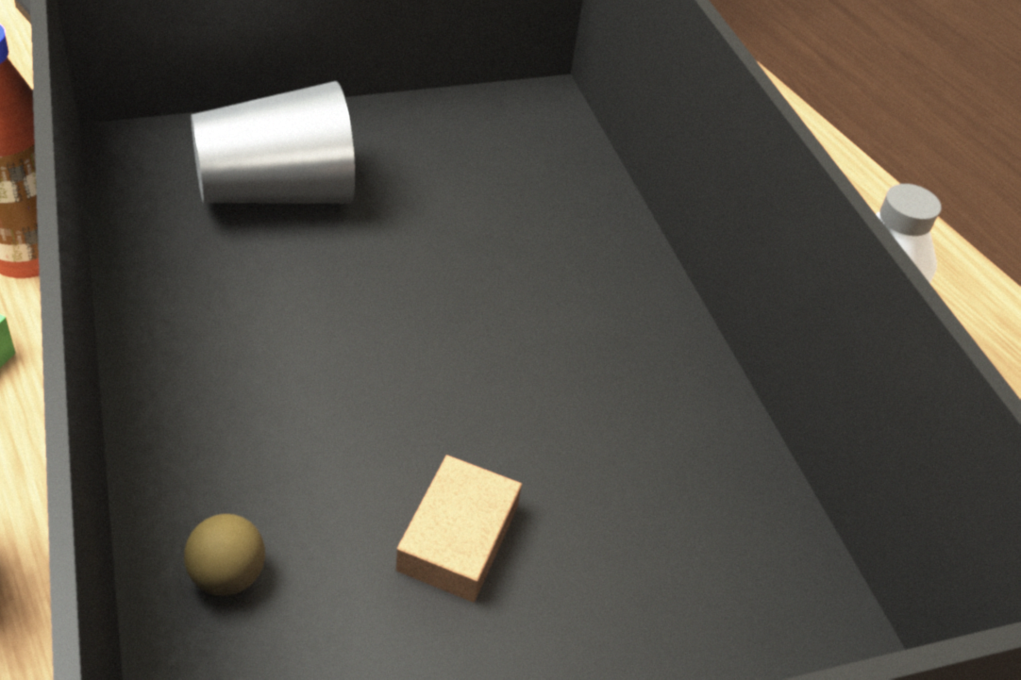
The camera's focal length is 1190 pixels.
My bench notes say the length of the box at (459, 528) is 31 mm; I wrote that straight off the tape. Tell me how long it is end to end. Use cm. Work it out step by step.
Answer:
Actual span ≈ 3.1 cm, as given
No estimate is needed, so the answer is 3.1 cm.
